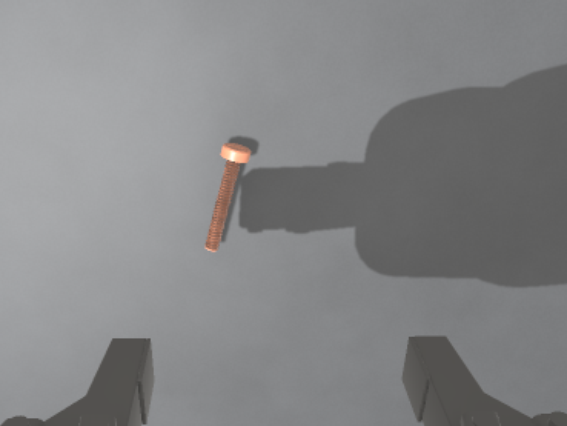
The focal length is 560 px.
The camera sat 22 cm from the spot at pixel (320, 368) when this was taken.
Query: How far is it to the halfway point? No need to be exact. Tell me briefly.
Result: Going by the figure you gave, it's 11 cm.
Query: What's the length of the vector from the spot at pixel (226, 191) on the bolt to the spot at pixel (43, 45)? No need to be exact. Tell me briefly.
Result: Straight line: 7 cm.
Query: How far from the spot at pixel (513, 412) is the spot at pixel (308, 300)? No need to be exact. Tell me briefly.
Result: It comes to 10 cm.
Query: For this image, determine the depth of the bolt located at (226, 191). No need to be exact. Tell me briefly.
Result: The depth is 18 cm.
